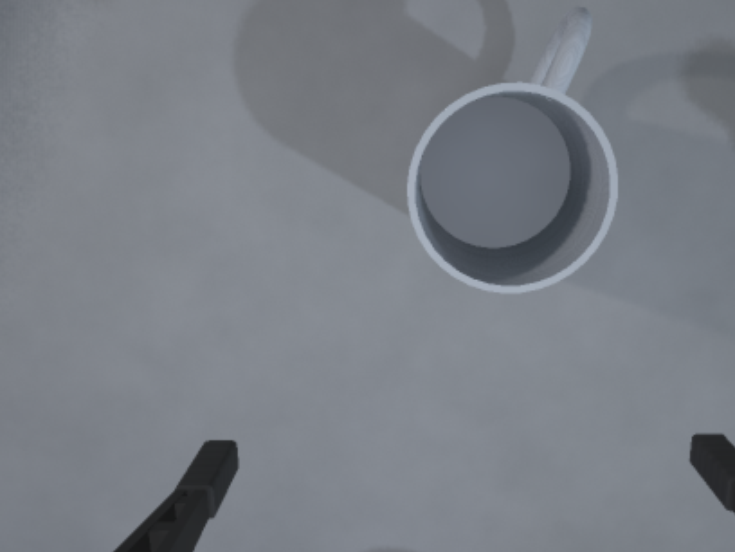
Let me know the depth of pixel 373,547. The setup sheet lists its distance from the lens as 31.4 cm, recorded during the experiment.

31.4 cm

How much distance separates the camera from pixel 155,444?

approximately 31.2 cm

